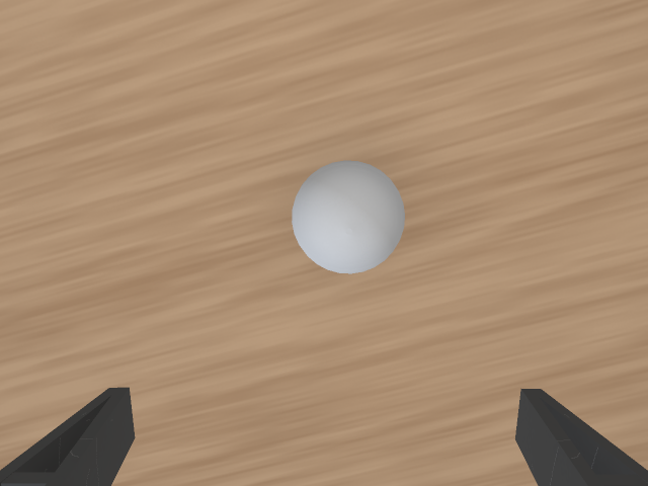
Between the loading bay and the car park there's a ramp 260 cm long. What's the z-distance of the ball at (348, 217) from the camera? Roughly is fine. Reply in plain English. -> The ball at (348, 217) sits about 17 cm away.
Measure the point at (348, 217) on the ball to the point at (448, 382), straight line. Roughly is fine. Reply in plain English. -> It's about 10 cm.
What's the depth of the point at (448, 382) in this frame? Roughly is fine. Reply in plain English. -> 23 cm, roughly.
